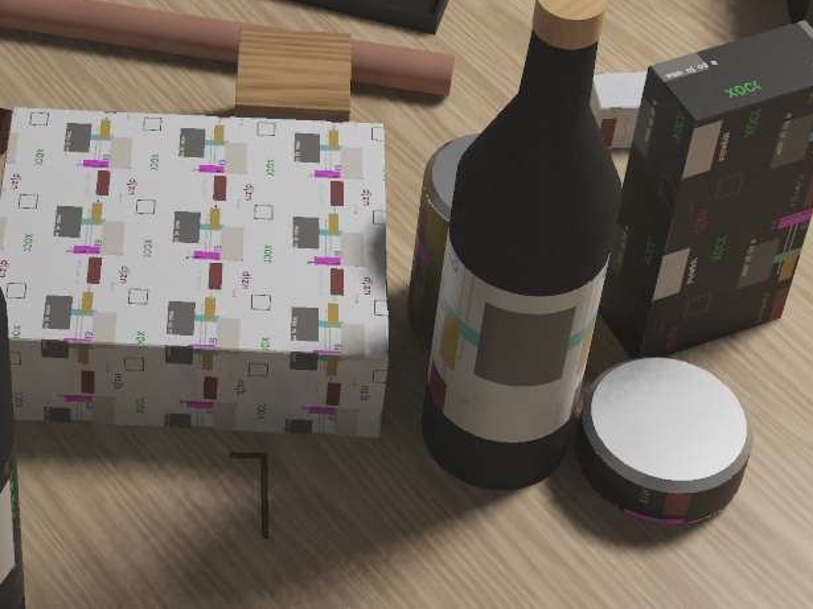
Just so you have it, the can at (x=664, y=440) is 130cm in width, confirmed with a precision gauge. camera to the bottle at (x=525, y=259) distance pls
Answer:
102.6cm
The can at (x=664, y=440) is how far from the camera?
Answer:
112.5cm
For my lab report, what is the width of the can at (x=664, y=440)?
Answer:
Roughly 8.3cm. The 130cm figure must have the wrong number or unit.
